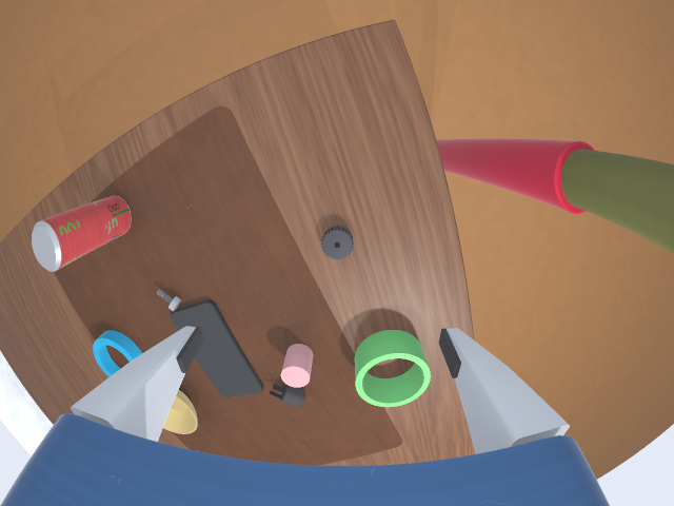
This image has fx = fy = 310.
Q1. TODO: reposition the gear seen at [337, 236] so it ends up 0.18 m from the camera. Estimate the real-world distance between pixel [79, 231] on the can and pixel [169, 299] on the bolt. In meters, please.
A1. 0.151 m

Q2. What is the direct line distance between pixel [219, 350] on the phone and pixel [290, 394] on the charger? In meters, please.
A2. 0.114 m

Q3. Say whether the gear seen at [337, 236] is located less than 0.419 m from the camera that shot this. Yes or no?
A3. yes

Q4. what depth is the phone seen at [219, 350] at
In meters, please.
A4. 0.384 m

